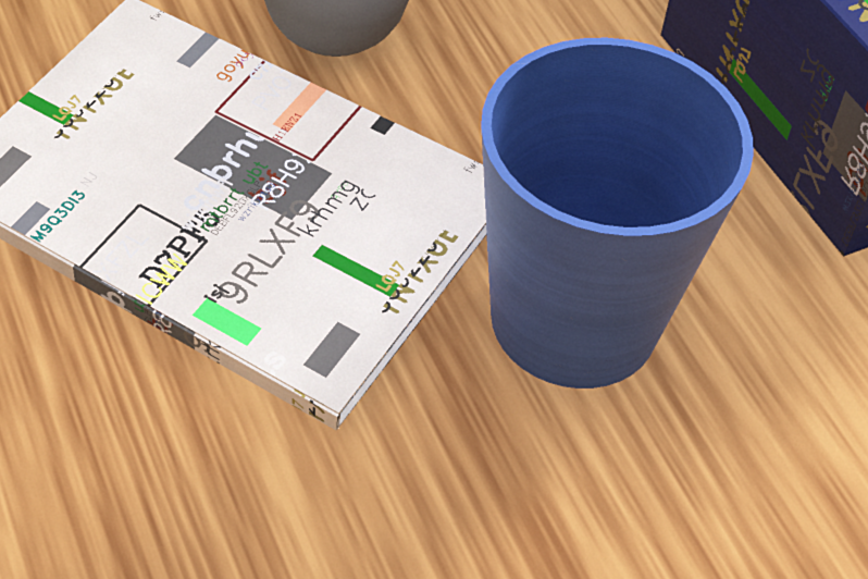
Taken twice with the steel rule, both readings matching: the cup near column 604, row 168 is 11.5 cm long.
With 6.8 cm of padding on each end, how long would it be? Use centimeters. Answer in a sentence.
That would be 25.1 cm.

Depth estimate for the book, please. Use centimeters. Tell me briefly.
62.5 cm.

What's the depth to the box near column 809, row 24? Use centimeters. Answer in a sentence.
It's 59 cm away.

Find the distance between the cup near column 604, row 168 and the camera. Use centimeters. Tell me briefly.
58.4 cm.

